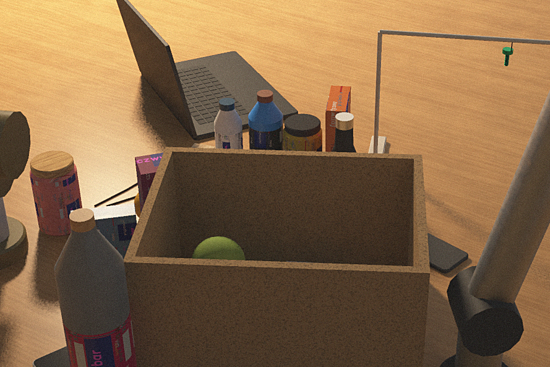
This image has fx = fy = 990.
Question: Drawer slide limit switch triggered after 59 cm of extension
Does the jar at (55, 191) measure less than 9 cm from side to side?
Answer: Yes.

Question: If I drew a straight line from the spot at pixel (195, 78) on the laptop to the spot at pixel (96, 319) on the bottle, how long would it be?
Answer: Somewhere around 104 cm.

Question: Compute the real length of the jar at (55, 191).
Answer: About 15 cm, I think.

